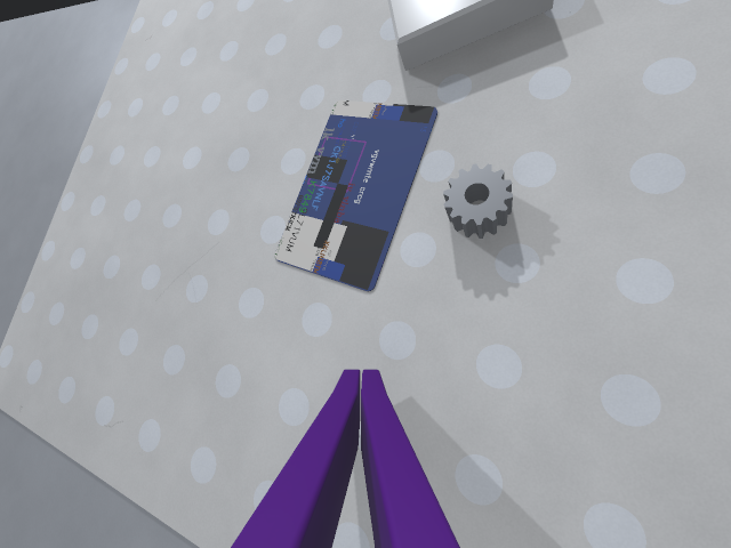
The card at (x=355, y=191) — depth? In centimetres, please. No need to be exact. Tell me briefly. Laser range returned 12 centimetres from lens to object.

From what you told me, 12 centimetres.

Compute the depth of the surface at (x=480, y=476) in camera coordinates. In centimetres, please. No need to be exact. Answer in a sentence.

It's 9 centimetres away.

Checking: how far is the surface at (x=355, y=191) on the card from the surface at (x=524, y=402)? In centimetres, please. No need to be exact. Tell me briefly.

Straight line: 8 centimetres.

